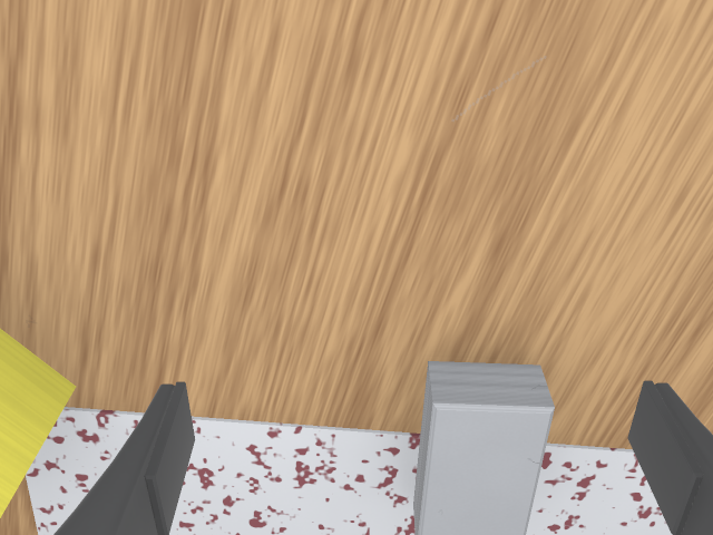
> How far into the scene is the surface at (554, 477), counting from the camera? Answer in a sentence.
The camera sees the surface at (554, 477) at a depth of 8.3 inches.
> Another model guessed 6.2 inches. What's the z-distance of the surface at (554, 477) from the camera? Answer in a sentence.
The surface at (554, 477) has a depth from the camera of 8.3 inches.
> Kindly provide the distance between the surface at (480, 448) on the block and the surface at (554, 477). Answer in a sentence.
The vector from the surface at (480, 448) on the block to the surface at (554, 477) has a length of 1.8 inches.
